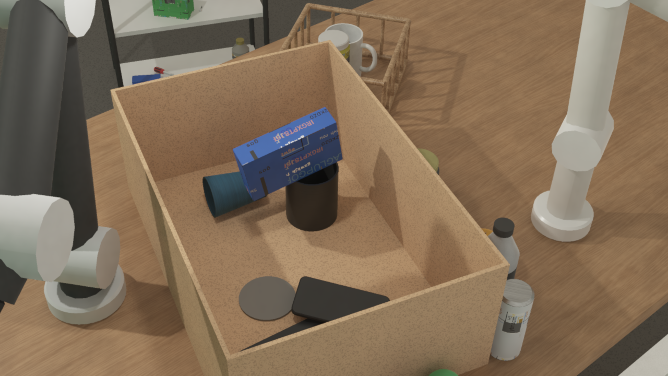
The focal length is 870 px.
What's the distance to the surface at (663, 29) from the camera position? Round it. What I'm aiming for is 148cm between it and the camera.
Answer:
~204cm
